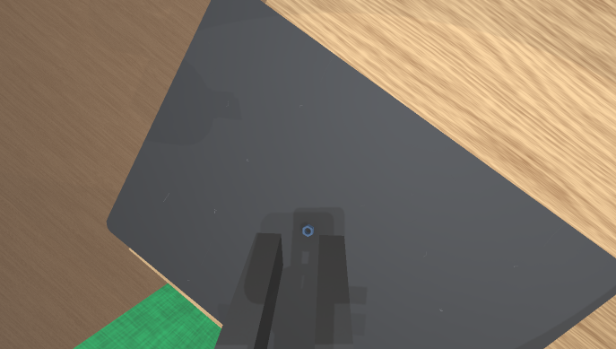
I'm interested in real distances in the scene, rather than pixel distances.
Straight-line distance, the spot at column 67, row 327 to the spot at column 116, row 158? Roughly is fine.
1.37 meters
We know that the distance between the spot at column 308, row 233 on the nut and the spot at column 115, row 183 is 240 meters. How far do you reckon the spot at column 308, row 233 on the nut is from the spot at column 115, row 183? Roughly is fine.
About 1.71 meters, going by the photo. Is 240 meters a typo?
